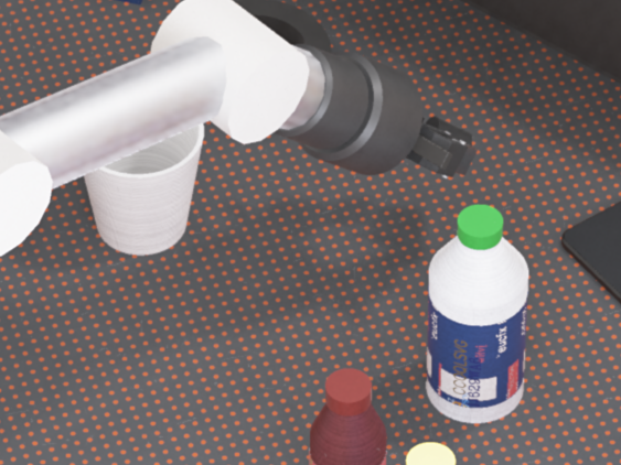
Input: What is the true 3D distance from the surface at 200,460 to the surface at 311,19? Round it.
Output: 0.4 m.
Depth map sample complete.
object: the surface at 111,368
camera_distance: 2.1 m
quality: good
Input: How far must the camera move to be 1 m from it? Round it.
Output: 1.1 m.
